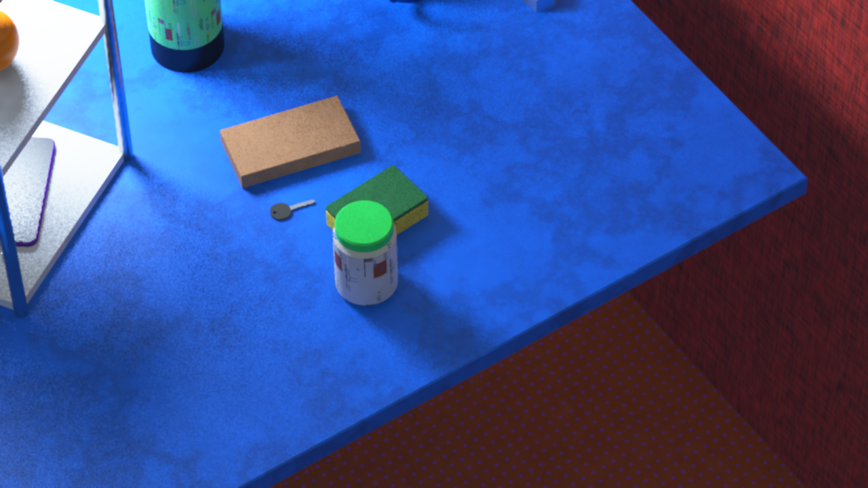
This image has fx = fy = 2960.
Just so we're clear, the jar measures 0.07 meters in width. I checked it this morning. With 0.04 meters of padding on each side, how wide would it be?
0.15 meters

